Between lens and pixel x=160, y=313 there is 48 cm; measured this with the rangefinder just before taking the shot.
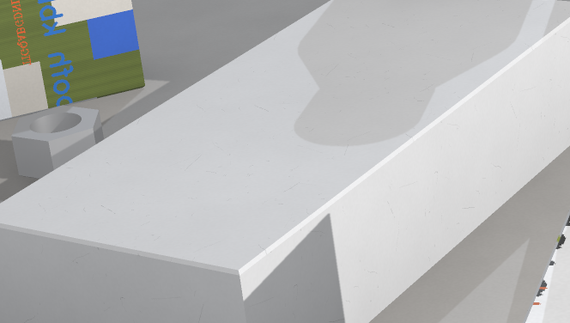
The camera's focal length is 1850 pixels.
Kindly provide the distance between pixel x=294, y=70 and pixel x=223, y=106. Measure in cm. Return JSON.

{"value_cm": 3}

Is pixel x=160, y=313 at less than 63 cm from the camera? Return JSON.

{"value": true}

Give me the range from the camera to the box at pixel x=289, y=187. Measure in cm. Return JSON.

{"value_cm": 50}

